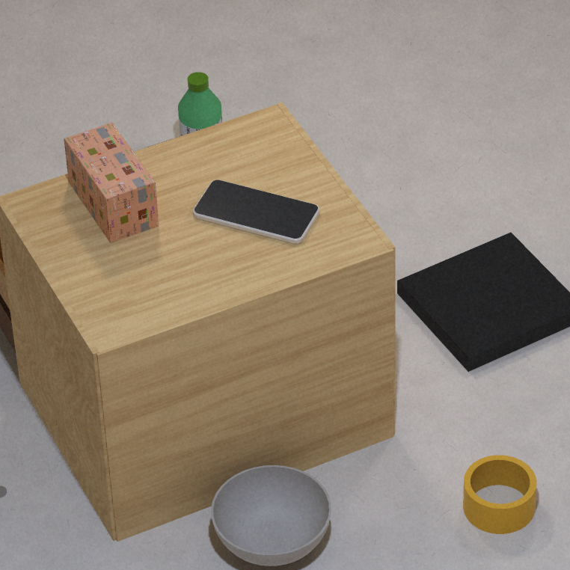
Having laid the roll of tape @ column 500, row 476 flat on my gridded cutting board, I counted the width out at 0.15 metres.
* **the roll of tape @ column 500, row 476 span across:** 0.15 metres
